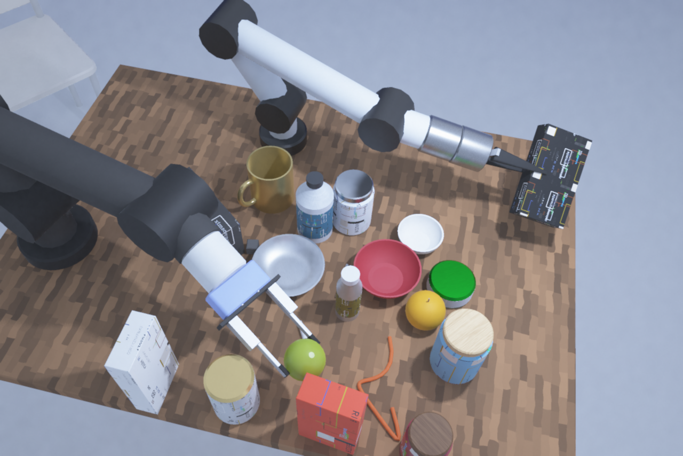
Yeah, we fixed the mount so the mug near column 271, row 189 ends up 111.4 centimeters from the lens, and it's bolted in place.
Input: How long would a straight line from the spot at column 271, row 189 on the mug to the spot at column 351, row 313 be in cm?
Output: 28 centimetres
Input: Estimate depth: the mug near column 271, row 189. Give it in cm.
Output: 111.4 centimetres
